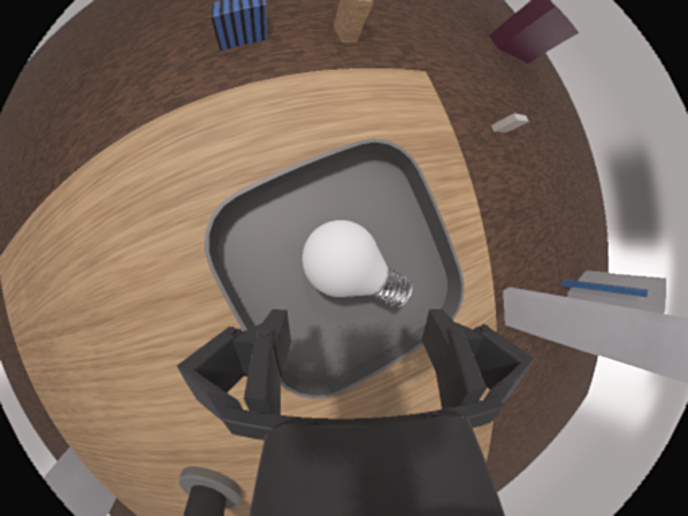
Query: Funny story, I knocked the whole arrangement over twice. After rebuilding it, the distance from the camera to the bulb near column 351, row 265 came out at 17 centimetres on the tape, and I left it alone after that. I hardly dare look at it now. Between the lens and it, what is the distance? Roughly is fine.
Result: 17 centimetres.
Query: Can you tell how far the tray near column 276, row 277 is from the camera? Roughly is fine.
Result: 22 centimetres.
